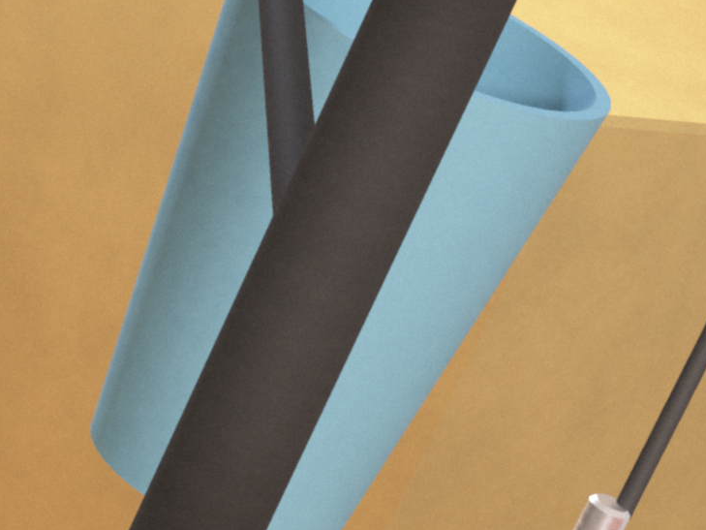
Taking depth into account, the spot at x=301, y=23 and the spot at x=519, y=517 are 1177 millimeters apart.
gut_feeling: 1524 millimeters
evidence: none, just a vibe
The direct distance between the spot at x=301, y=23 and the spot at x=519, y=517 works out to 1177 millimeters.
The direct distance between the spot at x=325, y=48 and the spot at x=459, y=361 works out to 1028 millimeters.
